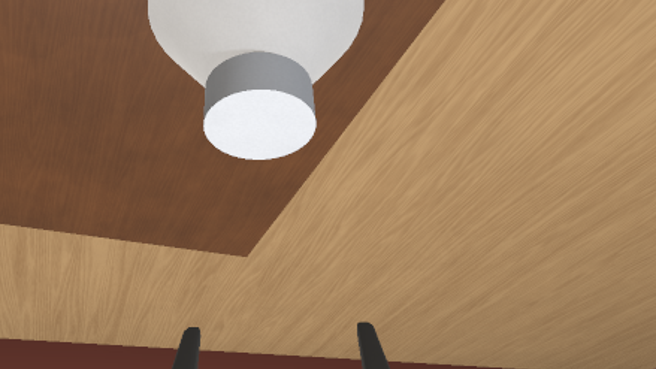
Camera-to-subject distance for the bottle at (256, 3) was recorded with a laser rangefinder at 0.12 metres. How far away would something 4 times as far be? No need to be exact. 0.48 metres
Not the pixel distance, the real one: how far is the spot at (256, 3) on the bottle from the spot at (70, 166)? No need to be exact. 0.23 metres
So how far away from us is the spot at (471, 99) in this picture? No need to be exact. 0.3 metres
